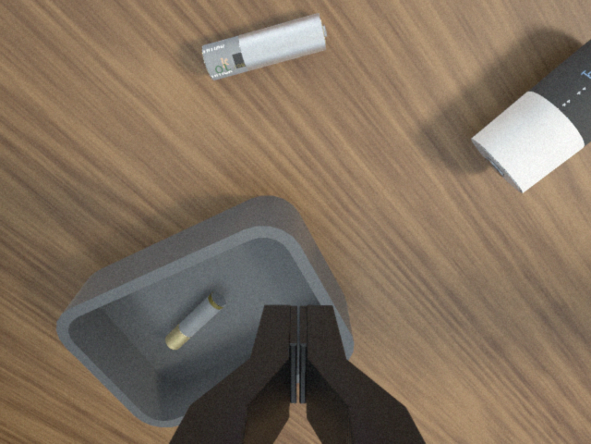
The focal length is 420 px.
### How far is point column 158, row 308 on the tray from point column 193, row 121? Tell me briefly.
Close to 4.4 inches.

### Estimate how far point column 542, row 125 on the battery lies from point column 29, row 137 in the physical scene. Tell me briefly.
Close to 9 inches.

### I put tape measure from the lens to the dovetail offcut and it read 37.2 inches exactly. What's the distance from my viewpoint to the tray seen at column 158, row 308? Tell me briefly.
9.5 inches.

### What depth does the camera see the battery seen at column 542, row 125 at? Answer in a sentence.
It's roughly 6.6 inches from the lens.

